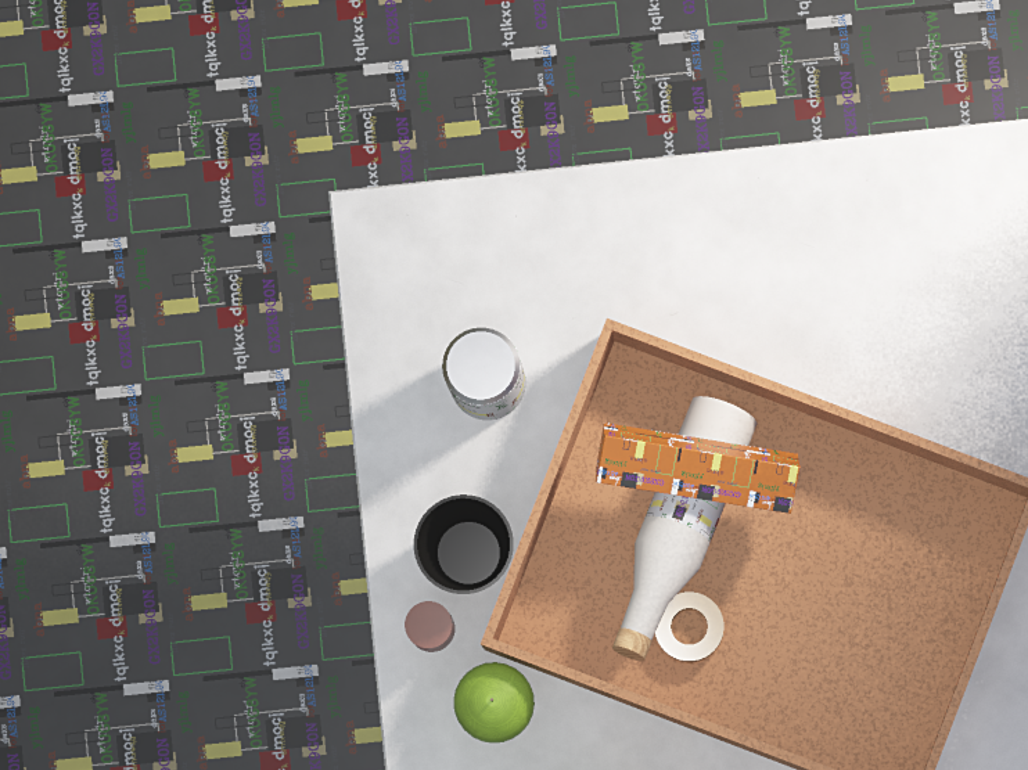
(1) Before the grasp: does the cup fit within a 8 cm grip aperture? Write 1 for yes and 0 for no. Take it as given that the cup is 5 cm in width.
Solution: 1
